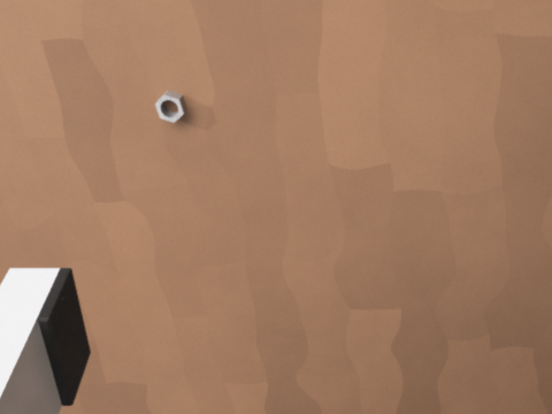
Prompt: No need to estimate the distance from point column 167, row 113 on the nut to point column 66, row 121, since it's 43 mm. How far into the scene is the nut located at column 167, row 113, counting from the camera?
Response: 238 mm.

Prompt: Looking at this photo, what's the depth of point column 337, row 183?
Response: 244 mm.

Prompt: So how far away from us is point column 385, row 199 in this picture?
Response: 244 mm.

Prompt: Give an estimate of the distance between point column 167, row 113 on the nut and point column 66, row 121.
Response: 43 mm.

